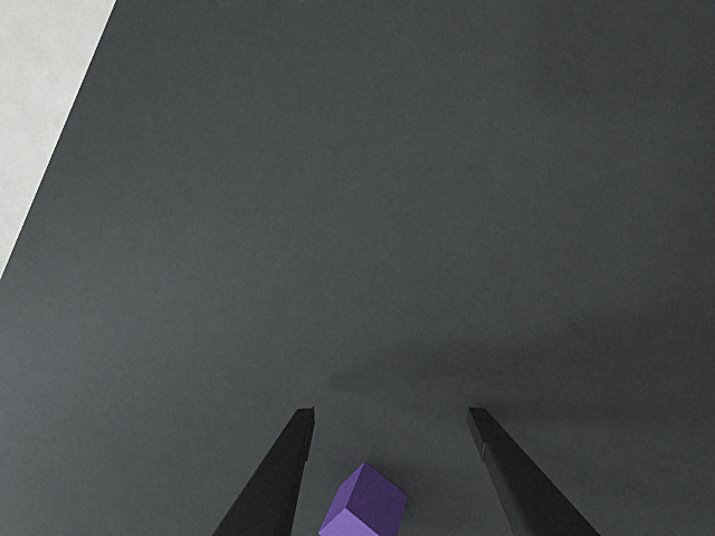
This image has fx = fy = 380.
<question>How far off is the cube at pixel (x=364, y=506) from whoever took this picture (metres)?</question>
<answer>0.18 metres.</answer>
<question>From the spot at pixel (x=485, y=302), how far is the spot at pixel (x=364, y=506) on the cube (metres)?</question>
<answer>0.113 metres.</answer>
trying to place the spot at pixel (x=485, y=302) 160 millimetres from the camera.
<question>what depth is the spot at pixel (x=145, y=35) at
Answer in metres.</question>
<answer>0.163 metres.</answer>
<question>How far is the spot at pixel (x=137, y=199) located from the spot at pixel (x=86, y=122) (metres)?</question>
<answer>0.044 metres.</answer>
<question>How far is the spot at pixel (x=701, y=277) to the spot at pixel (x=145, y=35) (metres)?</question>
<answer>0.227 metres.</answer>
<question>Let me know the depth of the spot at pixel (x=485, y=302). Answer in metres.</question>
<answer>0.15 metres.</answer>
